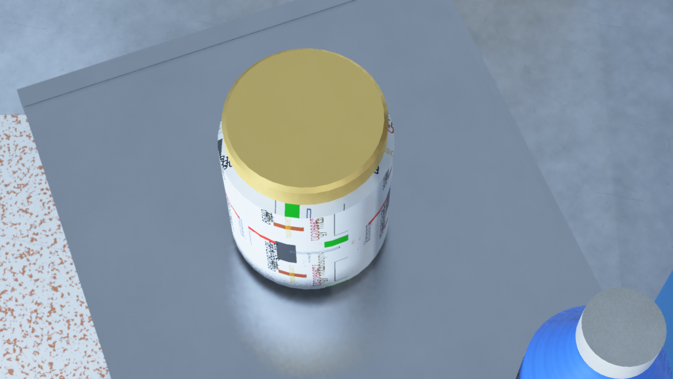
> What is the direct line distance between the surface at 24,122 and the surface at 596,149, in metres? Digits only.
1.247
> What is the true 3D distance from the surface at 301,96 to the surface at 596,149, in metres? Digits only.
1.903
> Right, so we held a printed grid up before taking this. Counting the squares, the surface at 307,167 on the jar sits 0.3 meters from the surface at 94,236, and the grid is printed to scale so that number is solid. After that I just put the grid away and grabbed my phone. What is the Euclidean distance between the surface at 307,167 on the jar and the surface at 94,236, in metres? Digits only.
0.3
